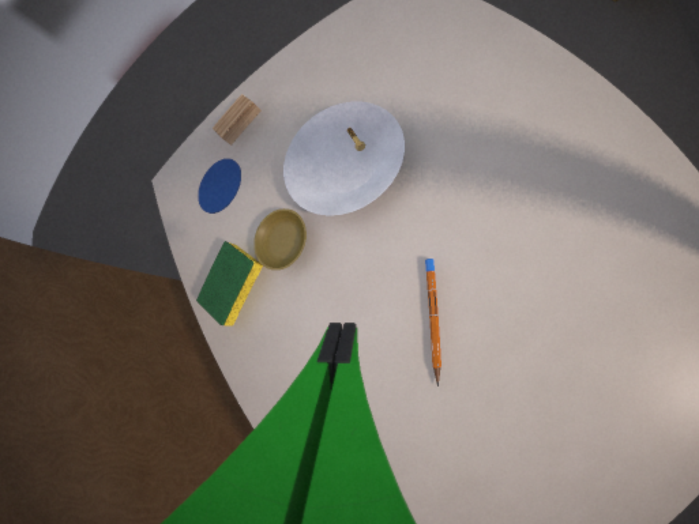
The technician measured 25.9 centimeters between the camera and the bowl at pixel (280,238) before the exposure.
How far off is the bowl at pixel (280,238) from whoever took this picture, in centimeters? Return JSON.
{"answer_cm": 25.9}
